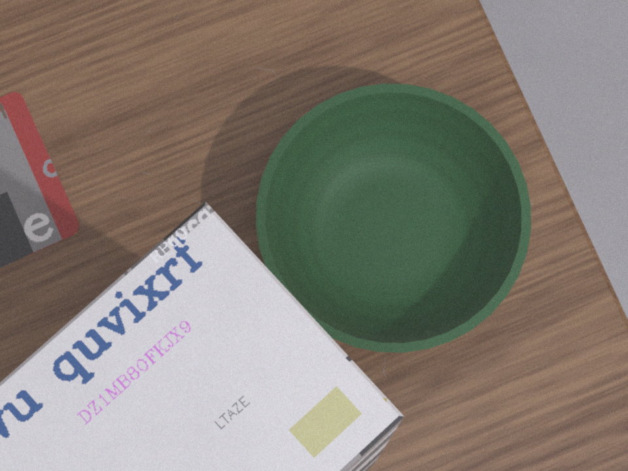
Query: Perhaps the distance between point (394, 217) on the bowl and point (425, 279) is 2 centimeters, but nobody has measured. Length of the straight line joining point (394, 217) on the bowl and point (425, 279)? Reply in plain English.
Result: Taking depth into account, point (394, 217) on the bowl and point (425, 279) are 2.3 centimeters apart.
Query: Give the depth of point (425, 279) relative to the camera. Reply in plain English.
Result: The z-distance from the camera to point (425, 279) is 51.4 centimeters.
